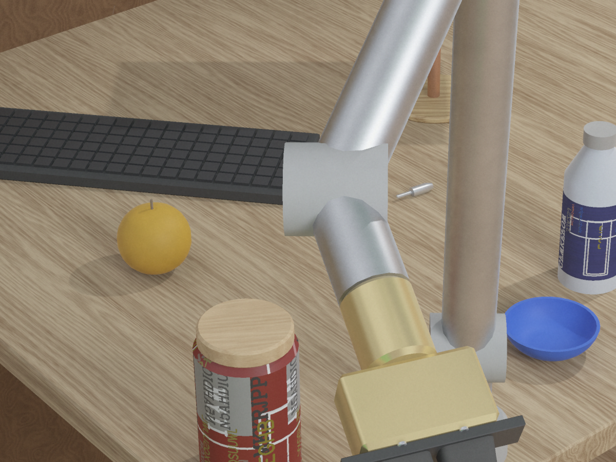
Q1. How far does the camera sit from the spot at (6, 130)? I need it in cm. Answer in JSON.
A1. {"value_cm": 189.4}

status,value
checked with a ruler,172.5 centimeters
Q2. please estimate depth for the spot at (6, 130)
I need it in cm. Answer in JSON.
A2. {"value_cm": 172.5}

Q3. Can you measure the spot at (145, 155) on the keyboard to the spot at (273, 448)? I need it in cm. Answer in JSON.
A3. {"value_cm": 49.2}

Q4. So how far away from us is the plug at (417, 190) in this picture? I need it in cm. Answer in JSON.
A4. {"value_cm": 163.1}

